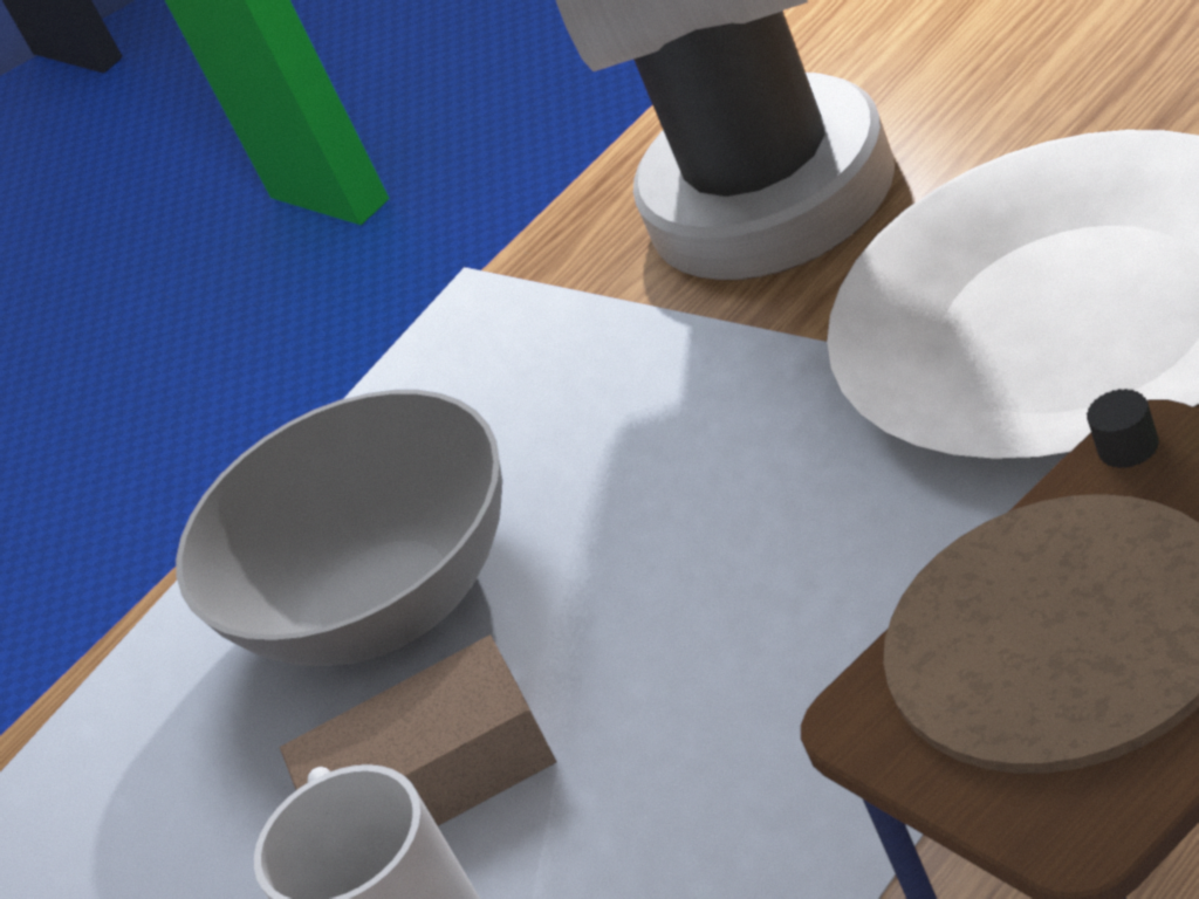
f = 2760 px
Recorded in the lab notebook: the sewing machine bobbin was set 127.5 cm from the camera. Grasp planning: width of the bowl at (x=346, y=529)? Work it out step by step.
Distance from the camera ≈ 126.4 cm
Opposite edges: (193, 610), (497, 458)
Apparent size = √((497 − 193)² + (610 − 458)²) = 340 px
Real size = distance from the camera × apparent size / focal length = 126.4 × 340 / 2760 = 15.6 cm
